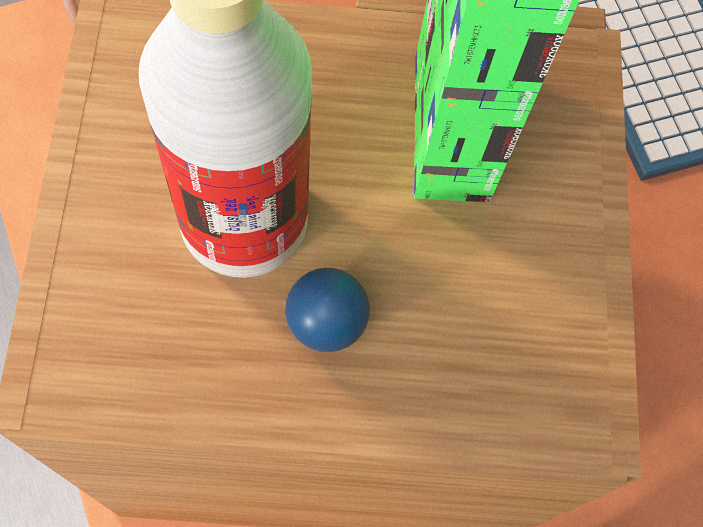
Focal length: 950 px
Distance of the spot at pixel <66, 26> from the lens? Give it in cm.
85.5 cm

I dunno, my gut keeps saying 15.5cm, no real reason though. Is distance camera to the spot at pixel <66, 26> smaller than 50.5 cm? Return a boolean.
false

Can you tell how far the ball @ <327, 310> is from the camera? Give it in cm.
41.4 cm

